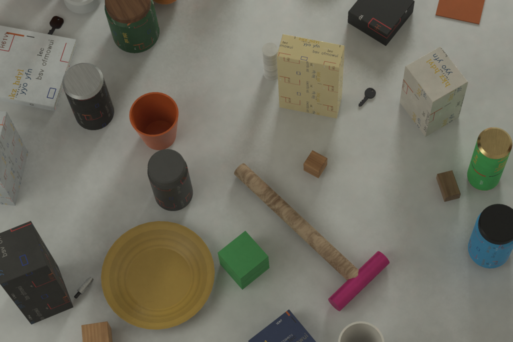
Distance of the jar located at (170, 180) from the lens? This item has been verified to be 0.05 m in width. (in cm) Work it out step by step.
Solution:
Actual span ≈ 5.0 cm (as stated)
Opposite edges: (151, 185), (188, 174)
Span in pixels = √((188 - 151)² + (185 - 174)²) = 39 px
Focal length ≈ 1190 px
Depth = focal length · actual span / span in pixels = 1190 · 5.0 / 39 = 152.6 cm
